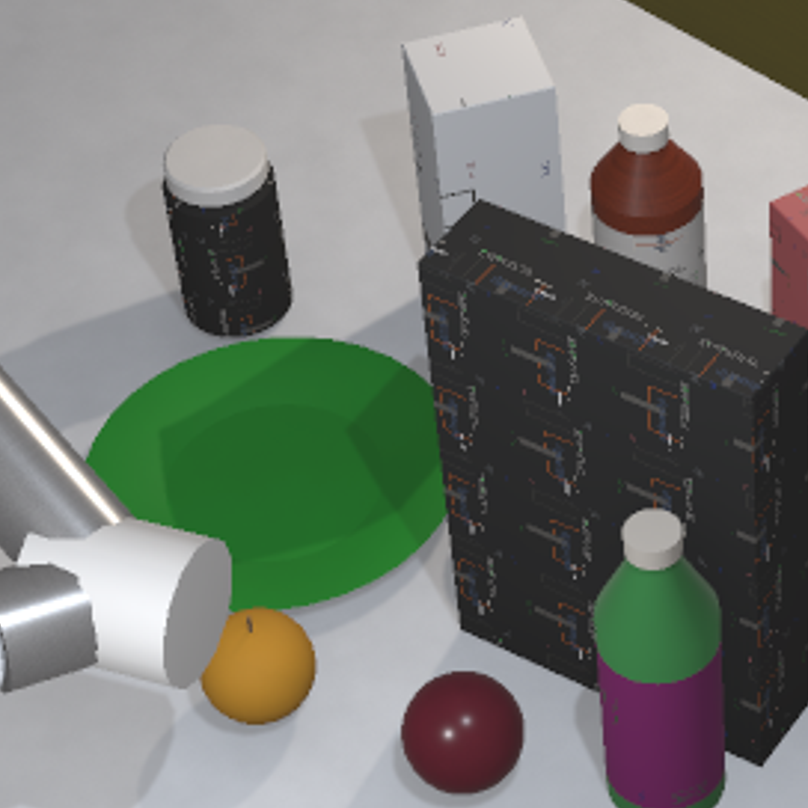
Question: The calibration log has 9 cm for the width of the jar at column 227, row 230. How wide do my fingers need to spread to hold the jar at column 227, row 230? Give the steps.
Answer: Physical size = 9.0 cm (as stated)
Answer: 9.0 cm
